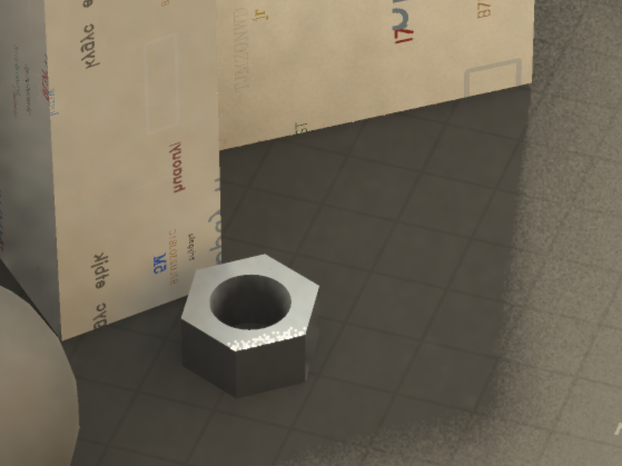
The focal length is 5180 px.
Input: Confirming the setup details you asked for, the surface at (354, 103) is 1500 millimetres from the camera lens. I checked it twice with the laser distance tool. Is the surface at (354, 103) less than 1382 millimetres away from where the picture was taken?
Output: nope
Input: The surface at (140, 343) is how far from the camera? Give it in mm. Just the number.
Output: 1436
